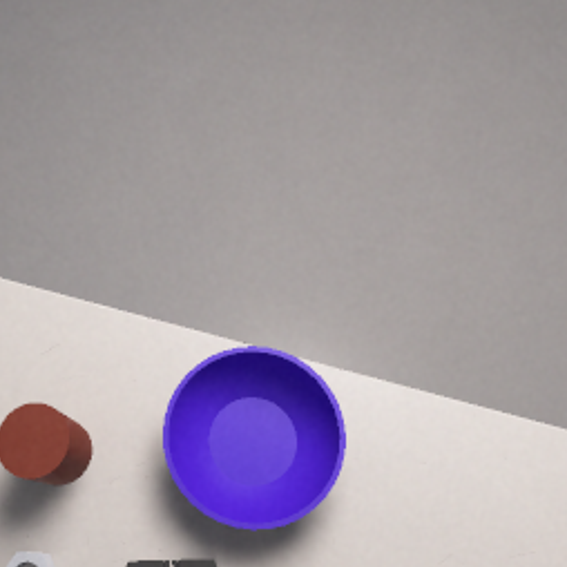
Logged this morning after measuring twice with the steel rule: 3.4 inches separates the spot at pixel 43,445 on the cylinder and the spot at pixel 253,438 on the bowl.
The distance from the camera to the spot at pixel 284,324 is 32.9 inches.
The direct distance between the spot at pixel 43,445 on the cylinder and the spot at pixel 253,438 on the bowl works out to 3.4 inches.
